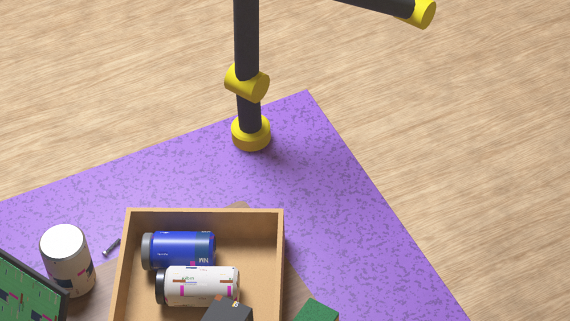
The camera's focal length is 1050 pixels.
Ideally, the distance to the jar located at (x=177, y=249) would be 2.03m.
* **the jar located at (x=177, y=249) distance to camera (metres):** 1.68
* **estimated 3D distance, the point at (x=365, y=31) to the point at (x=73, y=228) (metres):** 1.62
